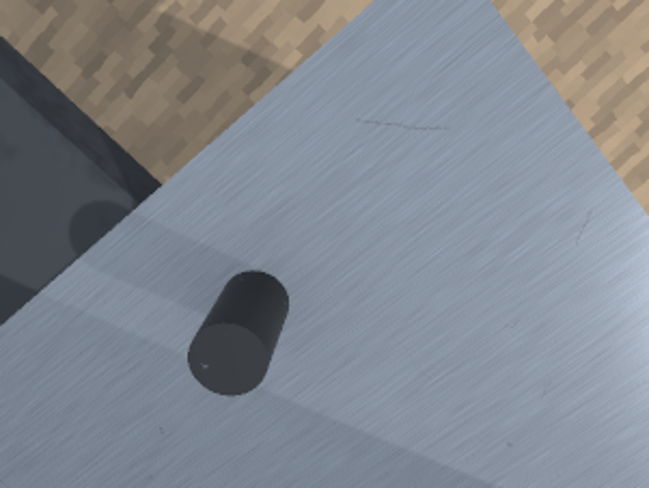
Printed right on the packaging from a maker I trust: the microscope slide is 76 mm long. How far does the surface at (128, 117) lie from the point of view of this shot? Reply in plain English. Close to 897 mm.
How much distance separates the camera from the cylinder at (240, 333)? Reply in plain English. 213 mm, roughly.
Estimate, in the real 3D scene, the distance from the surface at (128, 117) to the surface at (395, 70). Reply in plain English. About 718 mm.
